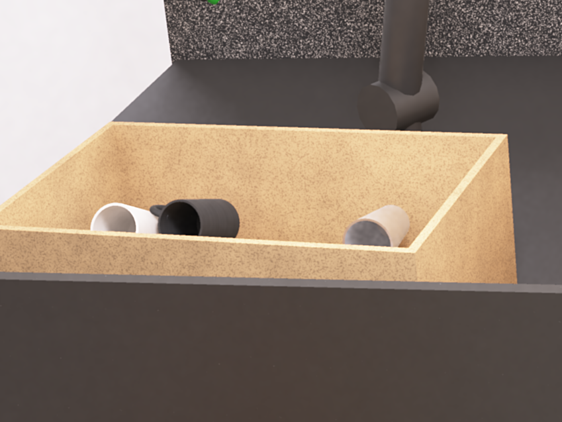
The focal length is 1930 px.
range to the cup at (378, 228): 2.65 m
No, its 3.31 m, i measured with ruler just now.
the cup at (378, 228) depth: 3.31 m
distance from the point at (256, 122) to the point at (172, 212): 1.02 m
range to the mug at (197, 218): 3.37 m
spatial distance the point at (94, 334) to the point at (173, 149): 0.86 m
